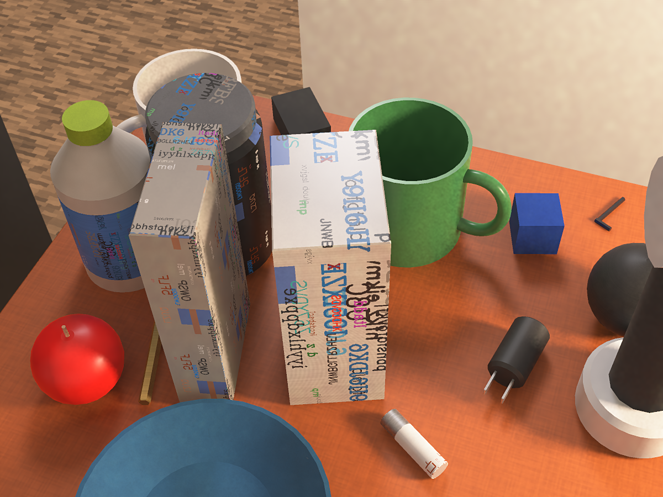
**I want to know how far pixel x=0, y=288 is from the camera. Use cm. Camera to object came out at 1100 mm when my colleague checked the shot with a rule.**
110 cm.

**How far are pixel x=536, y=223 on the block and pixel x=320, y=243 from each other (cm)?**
About 24.6 cm.

